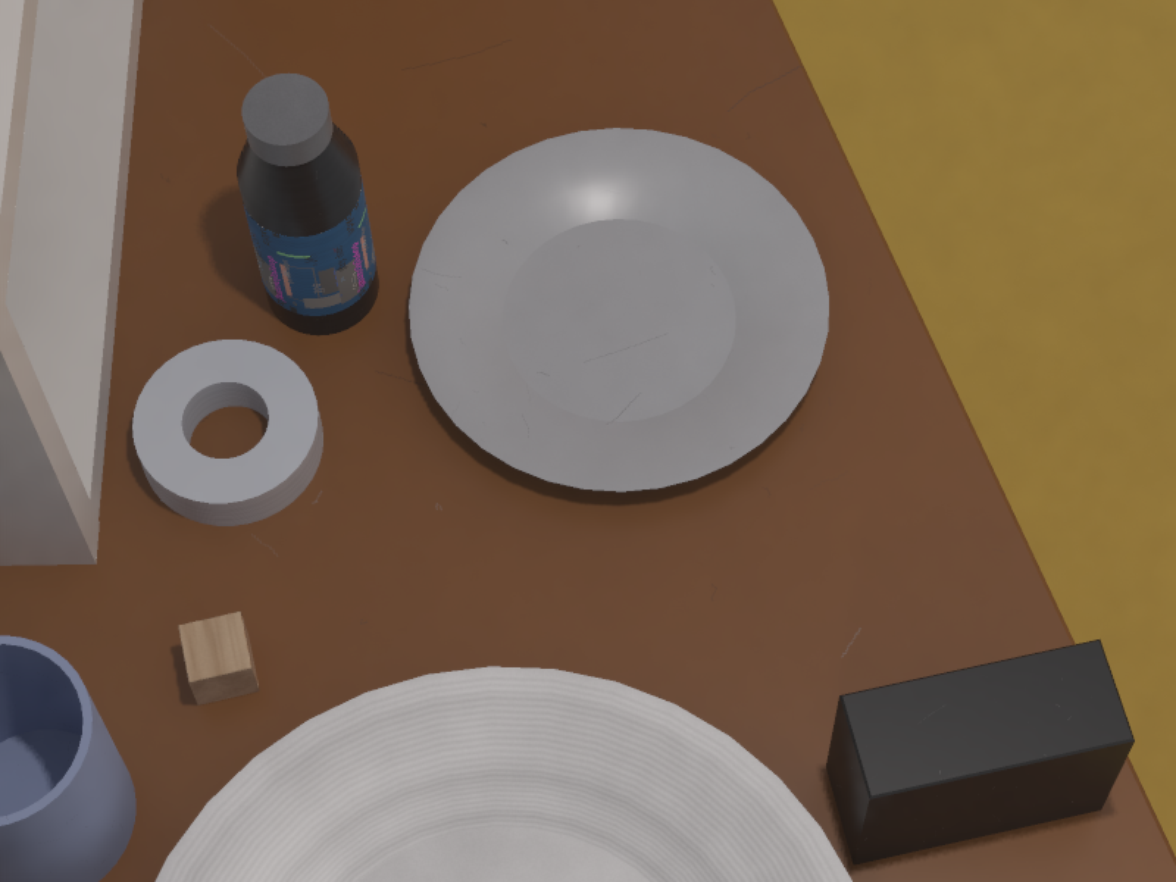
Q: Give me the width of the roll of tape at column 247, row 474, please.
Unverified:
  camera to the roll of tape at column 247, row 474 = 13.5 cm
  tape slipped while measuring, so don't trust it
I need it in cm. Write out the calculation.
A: Distance ≈ 93.7 cm
Endpoints: (141, 461), (317, 403)
Size in pixels = √((317 − 141)² + (461 − 403)²) = 185 px
Focal length ≈ 2560 px
True size = distance × size in pixels / focal length = 93.7 × 185 / 2560 = 6.8 cm
